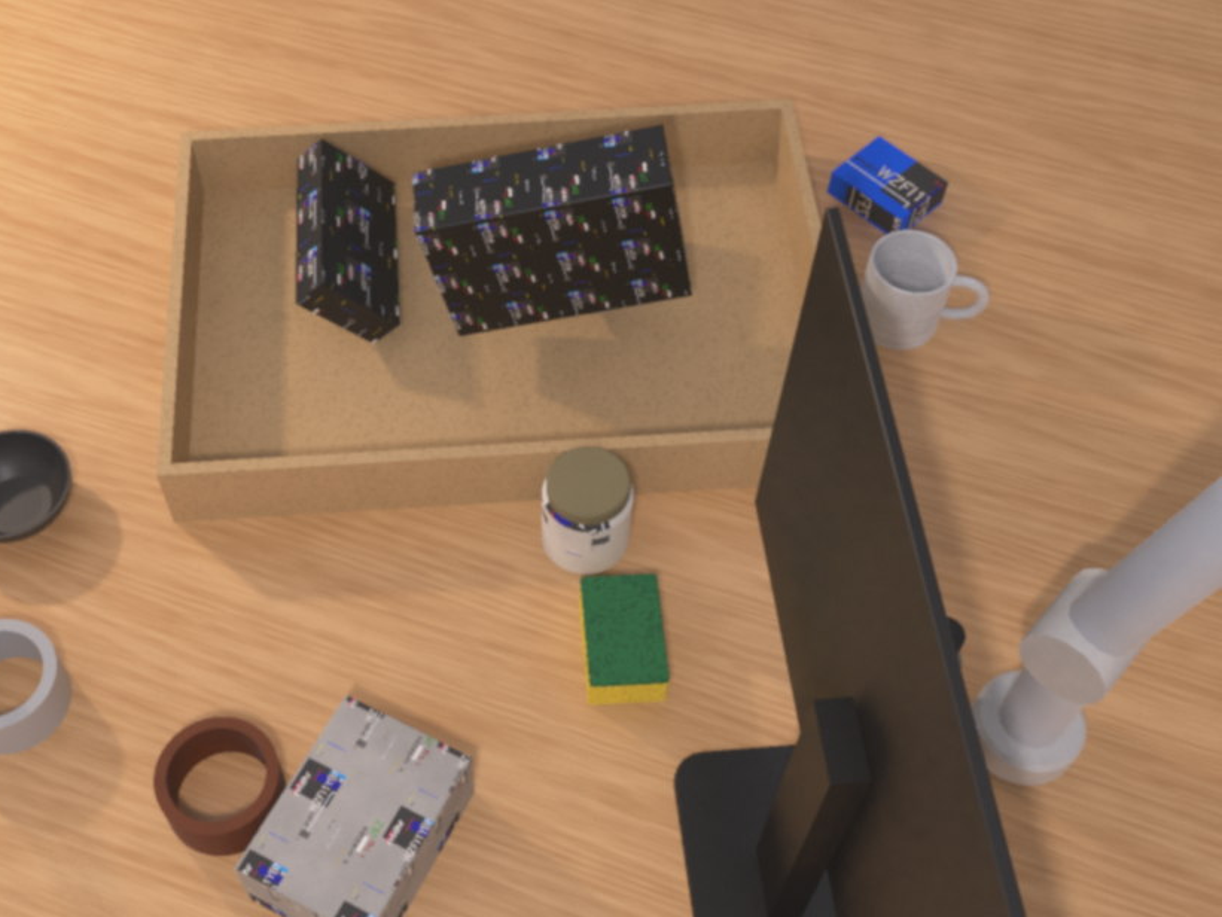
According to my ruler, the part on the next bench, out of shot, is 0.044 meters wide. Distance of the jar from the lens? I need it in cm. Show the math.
True size ≈ 7.3 cm
Endpoints: (542, 510), (631, 510)
Size in pixels = 631 − 542 = 89 px
Focal length ≈ 1520 px
Distance = focal length × true size ÷ size in pixels = 1520 × 7.3 ÷ 89 = 124.7 cm
